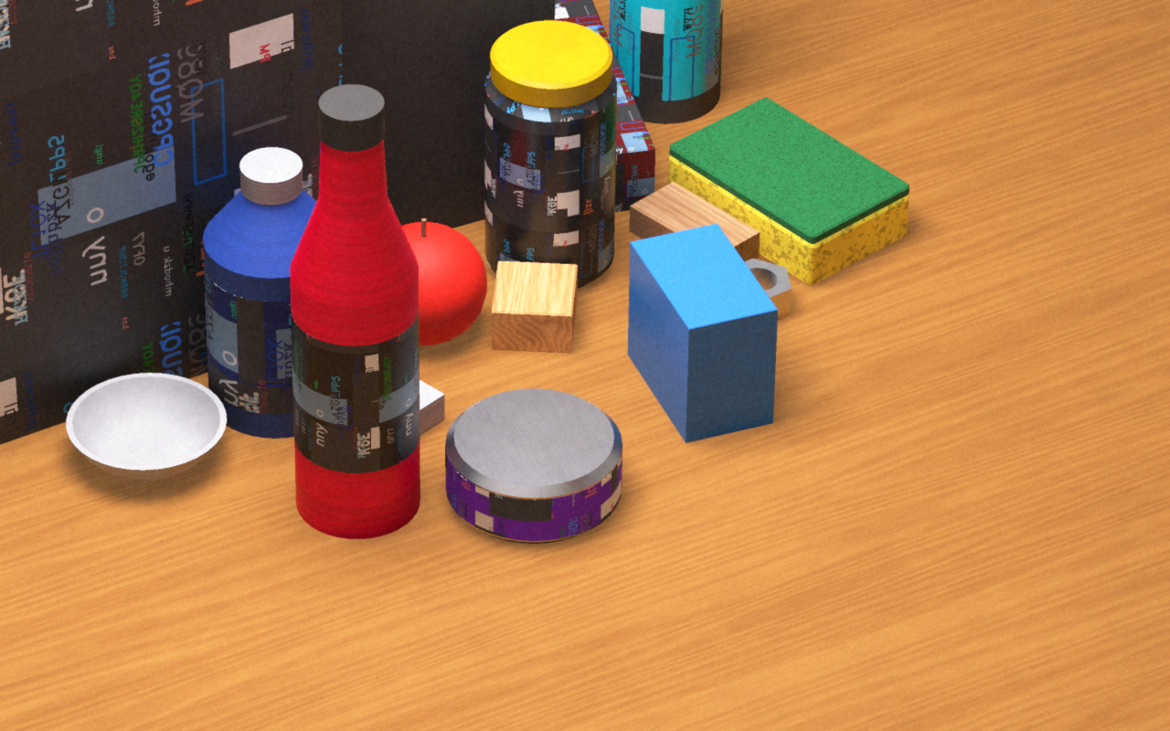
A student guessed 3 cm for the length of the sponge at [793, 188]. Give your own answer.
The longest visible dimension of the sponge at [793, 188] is 12 cm.
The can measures 8 cm across.
